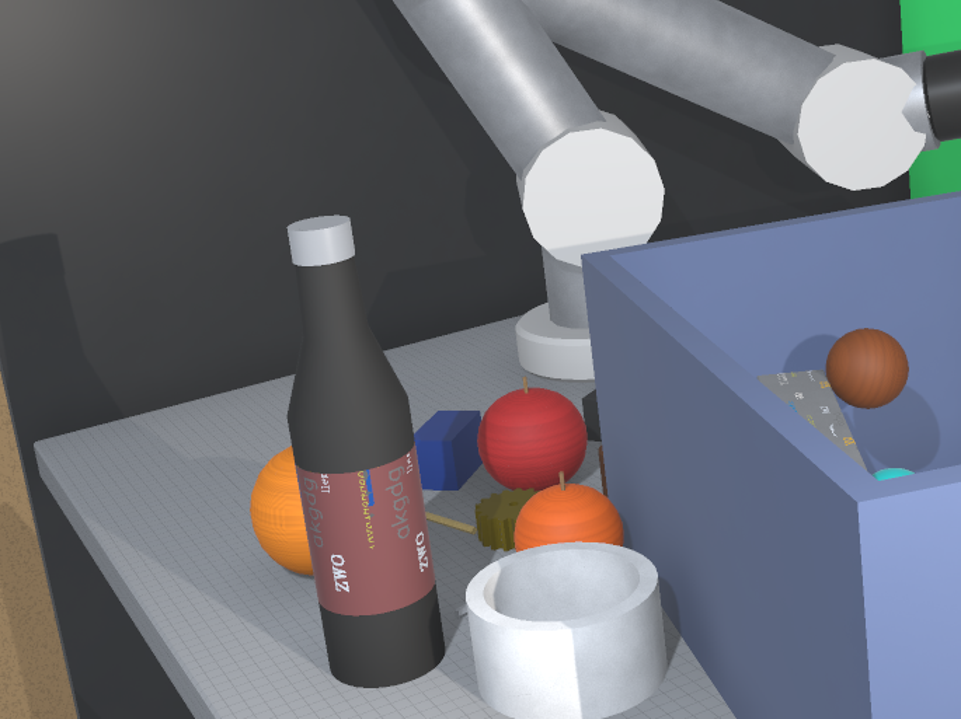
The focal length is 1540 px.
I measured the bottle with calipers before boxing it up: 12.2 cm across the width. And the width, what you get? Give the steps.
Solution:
Physical size ≈ 12.2 cm (your figure)
So the width is 12.2 cm.
